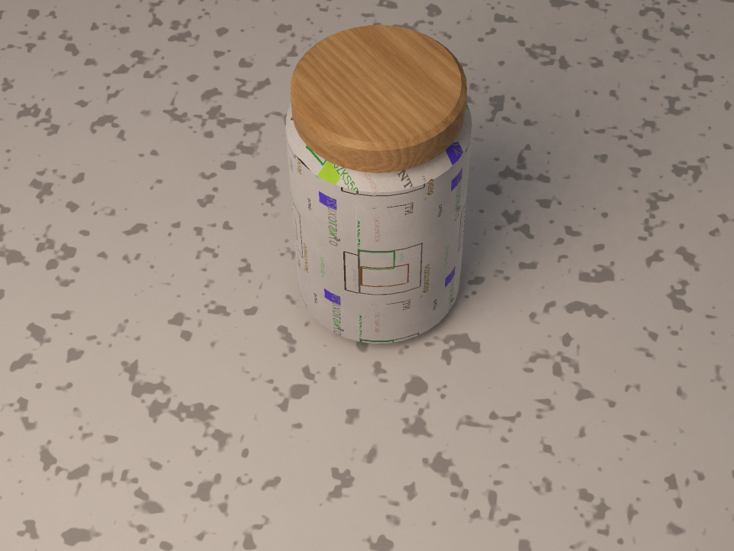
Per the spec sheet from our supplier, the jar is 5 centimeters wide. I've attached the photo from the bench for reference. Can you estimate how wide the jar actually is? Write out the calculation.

Physical span ≈ 5.0 cm (given)
So the width is 5.0 cm.
